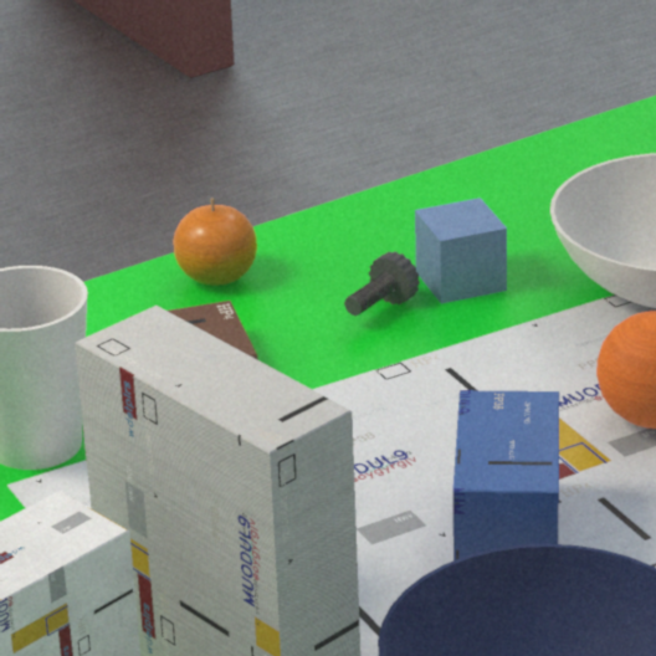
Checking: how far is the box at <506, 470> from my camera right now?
5.3 ft
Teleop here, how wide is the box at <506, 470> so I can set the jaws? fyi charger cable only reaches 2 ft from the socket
0.2 ft
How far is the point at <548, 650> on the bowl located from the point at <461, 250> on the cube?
1.5 ft
